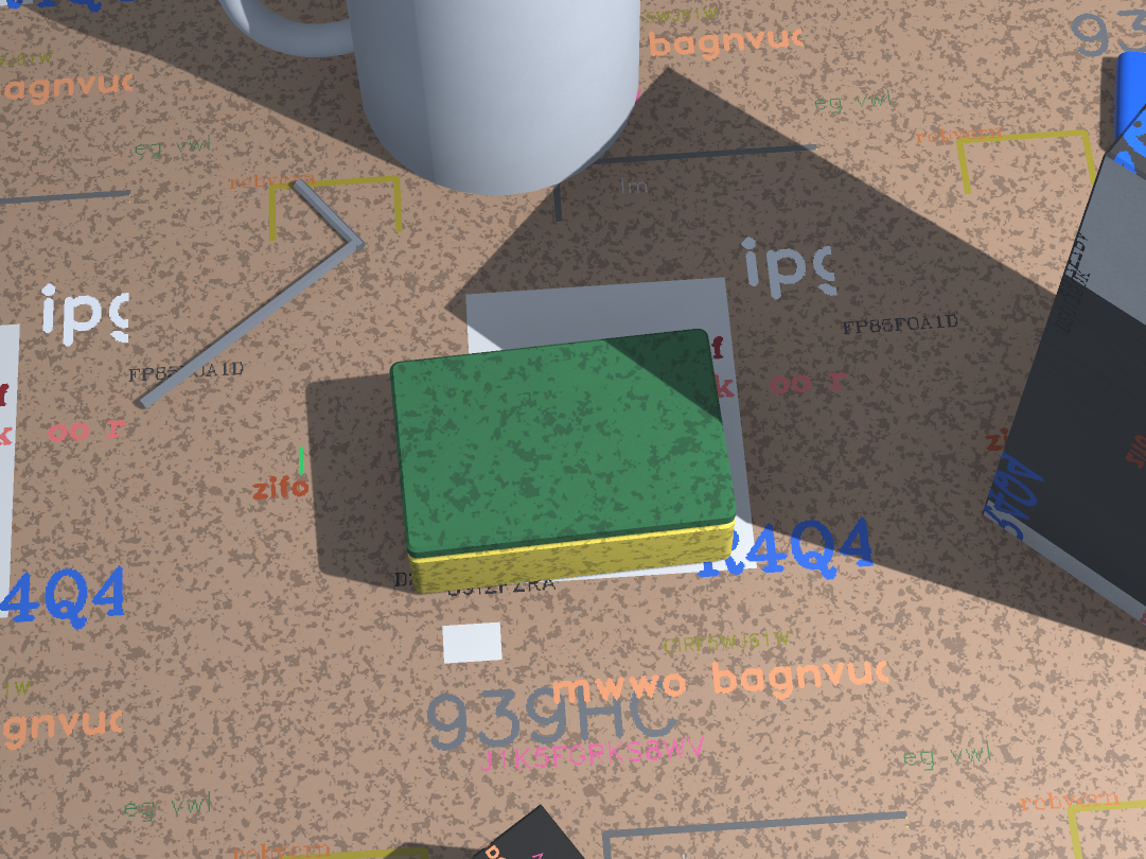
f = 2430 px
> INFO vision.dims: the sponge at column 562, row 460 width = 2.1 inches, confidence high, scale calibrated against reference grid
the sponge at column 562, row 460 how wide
2.1 inches
